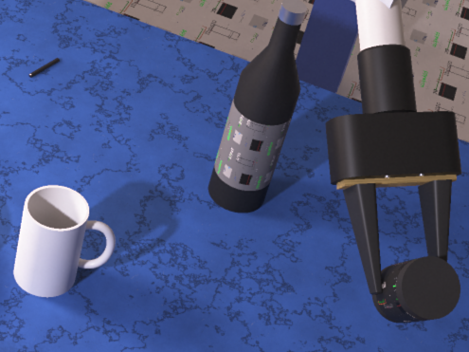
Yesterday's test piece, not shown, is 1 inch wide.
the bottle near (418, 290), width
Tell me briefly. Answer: Somewhere near 2.1 inches.
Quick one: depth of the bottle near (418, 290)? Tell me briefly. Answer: Estimated at 42.4 inches.
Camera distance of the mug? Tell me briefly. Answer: Roughly 52.8 inches from the viewpoint.
